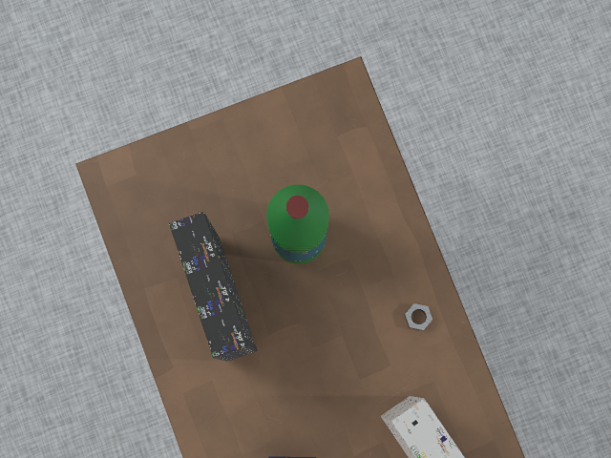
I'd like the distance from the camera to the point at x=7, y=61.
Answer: Depth: 2.68 meters.
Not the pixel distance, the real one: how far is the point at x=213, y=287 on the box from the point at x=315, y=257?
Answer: They're about 0.3 meters apart.
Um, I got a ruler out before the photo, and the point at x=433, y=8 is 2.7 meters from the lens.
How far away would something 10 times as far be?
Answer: Going by the figure you gave, it's 27 meters.
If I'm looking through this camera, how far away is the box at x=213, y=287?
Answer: The camera is 1.47 meters from the box at x=213, y=287.
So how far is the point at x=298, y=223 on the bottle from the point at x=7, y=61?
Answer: I get 1.47 meters.
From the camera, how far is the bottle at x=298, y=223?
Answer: 1.48 meters from the camera.
